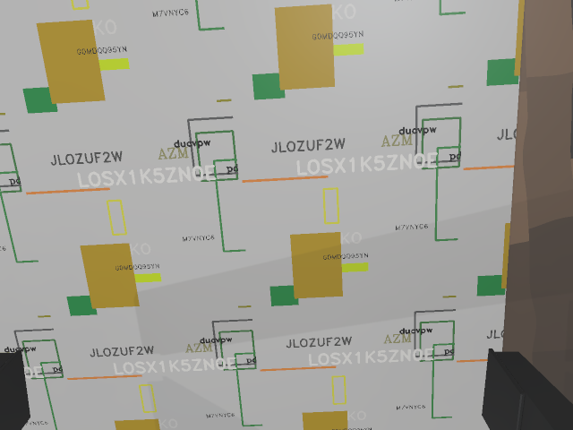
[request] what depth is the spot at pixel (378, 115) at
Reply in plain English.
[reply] The distance between the lens and the spot at pixel (378, 115) is 5.1 inches.
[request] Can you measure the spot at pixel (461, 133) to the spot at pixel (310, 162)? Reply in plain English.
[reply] The segment joining the spot at pixel (461, 133) and the spot at pixel (310, 162) has a length of 1.4 inches.
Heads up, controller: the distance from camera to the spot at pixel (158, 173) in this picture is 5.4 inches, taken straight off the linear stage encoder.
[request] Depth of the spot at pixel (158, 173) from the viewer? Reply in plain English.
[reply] The spot at pixel (158, 173) has a depth from the camera of 5.4 inches.
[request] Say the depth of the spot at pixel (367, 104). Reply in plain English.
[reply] The spot at pixel (367, 104) is at a depth of 5.1 inches.
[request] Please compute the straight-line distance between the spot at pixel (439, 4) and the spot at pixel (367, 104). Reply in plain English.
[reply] In the real scene, the spot at pixel (439, 4) and the spot at pixel (367, 104) are separated by 1 inch, point to point.
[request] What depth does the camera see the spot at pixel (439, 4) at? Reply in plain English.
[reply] The spot at pixel (439, 4) sits 4.8 inches from the camera.
